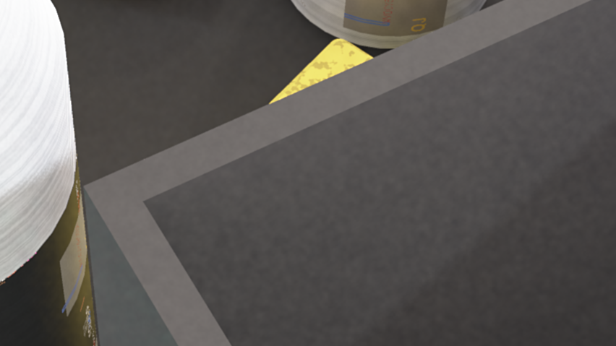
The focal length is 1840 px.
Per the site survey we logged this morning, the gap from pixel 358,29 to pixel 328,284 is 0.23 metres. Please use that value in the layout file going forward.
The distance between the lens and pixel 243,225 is 0.34 metres.
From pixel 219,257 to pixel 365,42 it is 0.27 metres.
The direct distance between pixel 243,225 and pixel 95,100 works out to 0.26 metres.
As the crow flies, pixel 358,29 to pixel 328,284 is 0.23 metres.
